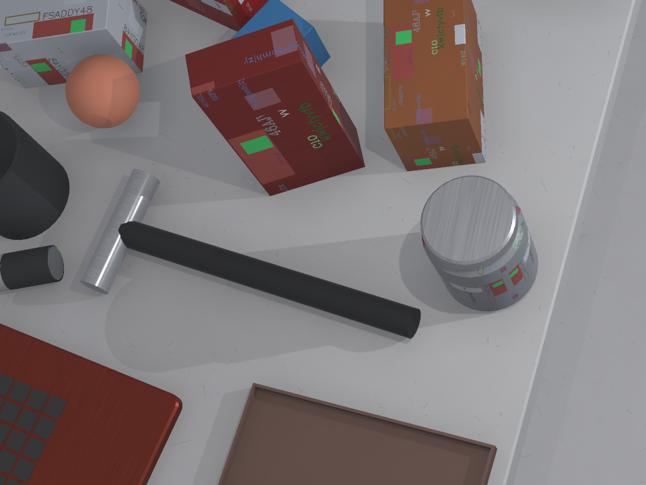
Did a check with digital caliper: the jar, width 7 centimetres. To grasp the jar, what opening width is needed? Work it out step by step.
Actual size = 7.0 cm, as given
So the width is 7.0 cm.
